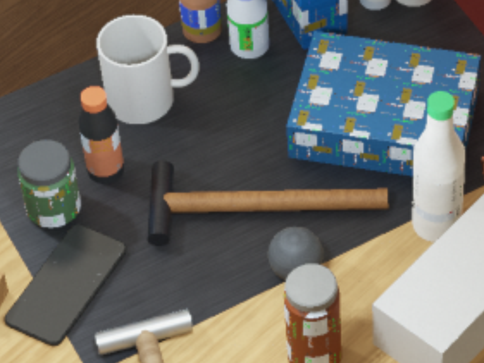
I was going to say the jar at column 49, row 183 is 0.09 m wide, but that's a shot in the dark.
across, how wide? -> Close to 0.06 m.
